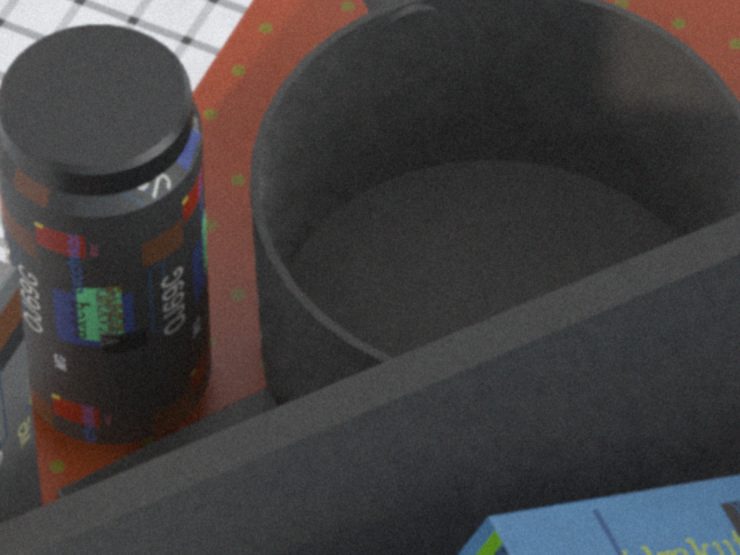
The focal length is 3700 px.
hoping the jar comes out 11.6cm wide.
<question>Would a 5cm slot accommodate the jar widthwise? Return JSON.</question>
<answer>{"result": false}</answer>
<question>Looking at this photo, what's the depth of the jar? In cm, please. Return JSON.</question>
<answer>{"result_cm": 117.2}</answer>
